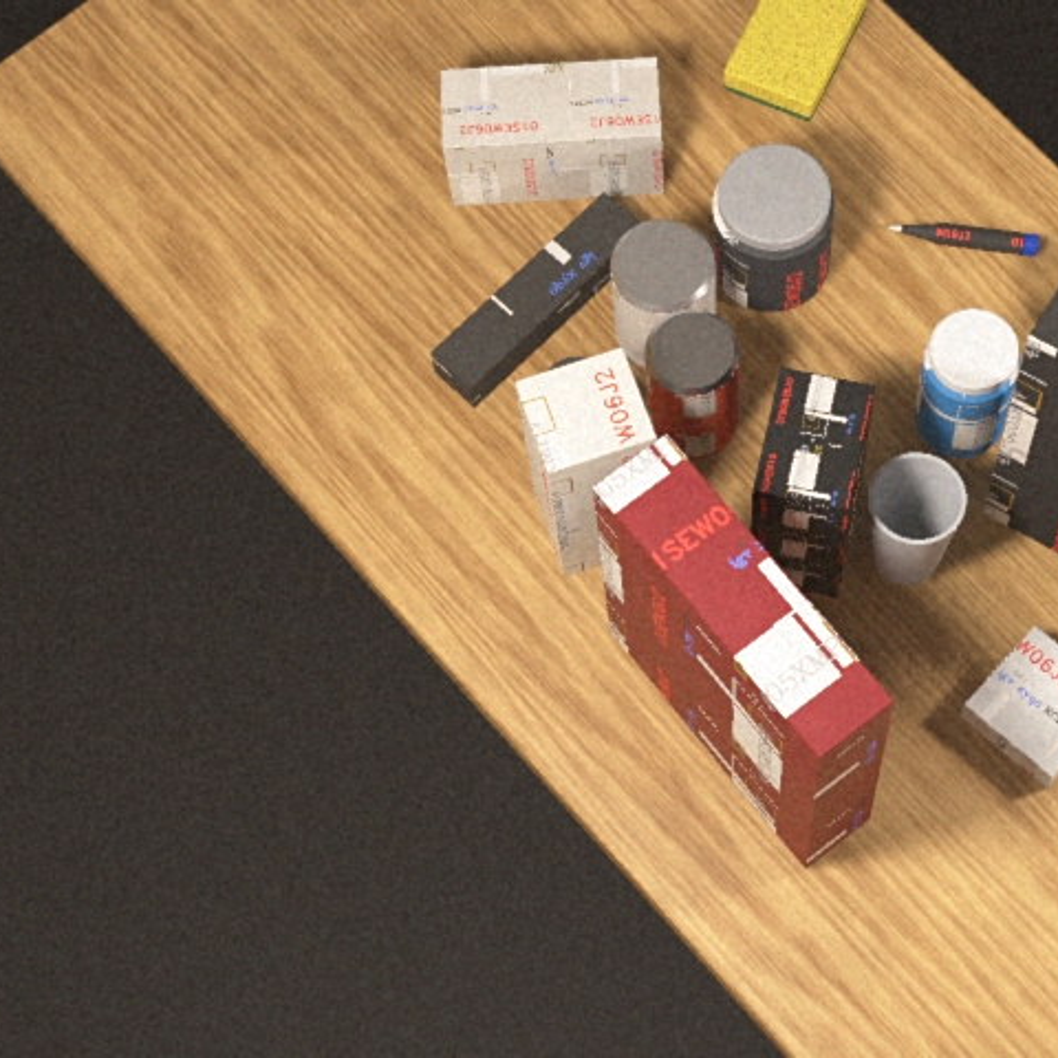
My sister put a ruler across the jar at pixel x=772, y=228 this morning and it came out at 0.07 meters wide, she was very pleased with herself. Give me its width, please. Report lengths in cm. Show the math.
Actual size ≈ 7.0 cm (from the question)
No estimate is needed, so the answer is 7.0 cm.
